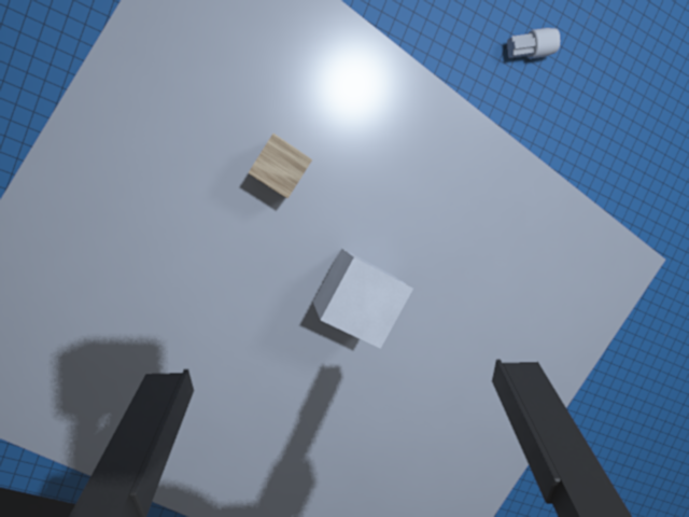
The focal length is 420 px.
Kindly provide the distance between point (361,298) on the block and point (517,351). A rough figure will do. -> roughly 6in
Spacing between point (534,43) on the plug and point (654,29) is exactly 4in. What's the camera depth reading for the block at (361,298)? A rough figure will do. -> roughly 10in
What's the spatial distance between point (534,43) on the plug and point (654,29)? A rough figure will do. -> 4in
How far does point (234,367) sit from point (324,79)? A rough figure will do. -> roughly 8in
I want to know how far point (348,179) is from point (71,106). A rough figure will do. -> roughly 6in
